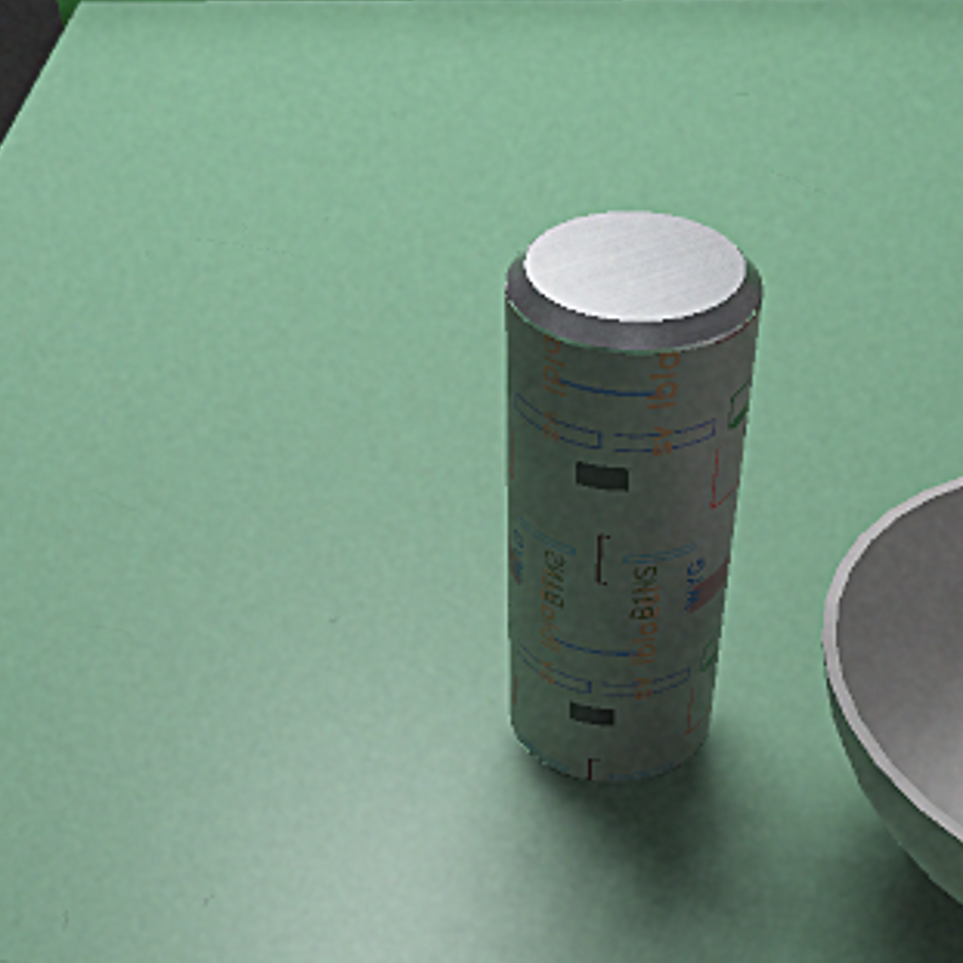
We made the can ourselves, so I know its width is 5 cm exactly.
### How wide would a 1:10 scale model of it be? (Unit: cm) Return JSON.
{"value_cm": 0.5}

